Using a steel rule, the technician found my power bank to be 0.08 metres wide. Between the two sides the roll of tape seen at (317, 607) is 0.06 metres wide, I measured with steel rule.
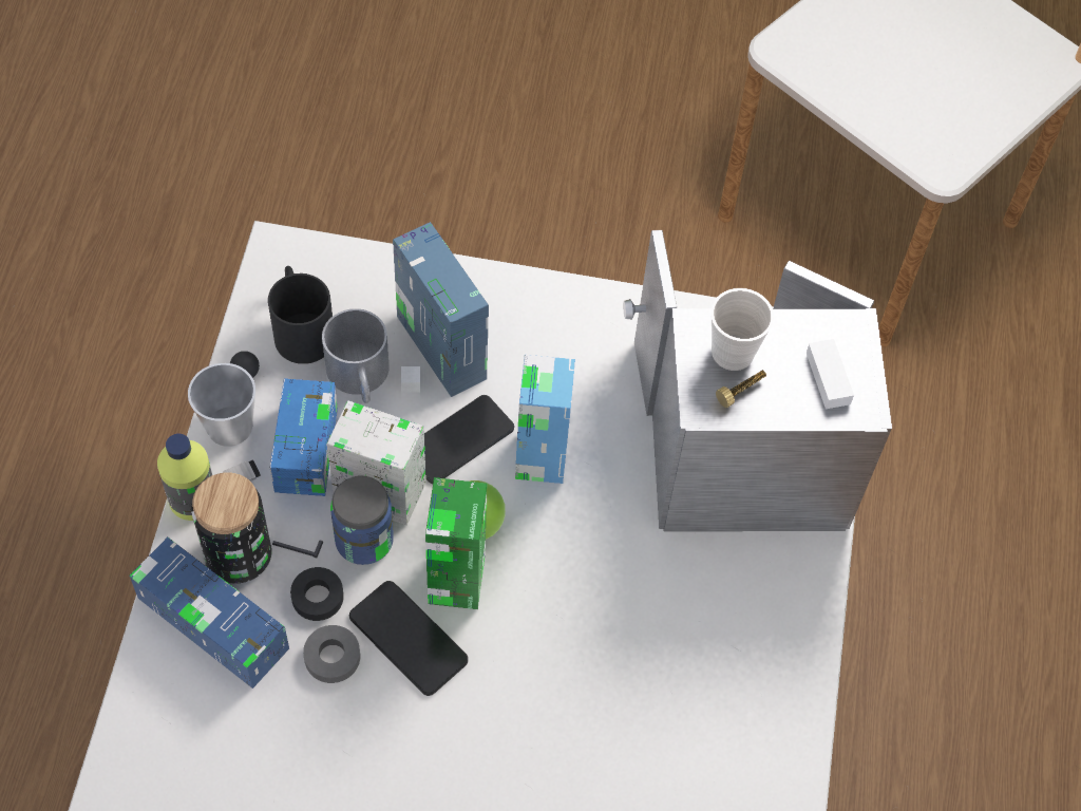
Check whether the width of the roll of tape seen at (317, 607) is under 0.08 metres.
Yes
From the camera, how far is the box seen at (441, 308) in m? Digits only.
2.07
